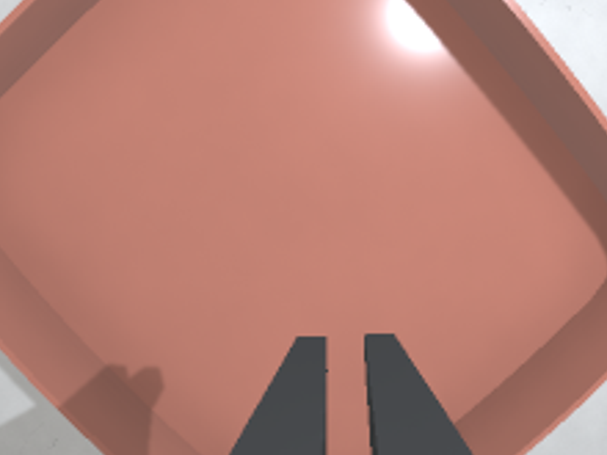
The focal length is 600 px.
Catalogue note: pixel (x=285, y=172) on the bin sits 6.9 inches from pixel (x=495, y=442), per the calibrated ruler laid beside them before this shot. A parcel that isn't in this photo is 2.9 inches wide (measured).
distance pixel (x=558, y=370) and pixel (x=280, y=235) 6.4 inches
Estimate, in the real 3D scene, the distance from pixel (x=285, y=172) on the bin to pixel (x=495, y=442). 6.9 inches
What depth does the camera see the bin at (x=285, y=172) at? 11.7 inches
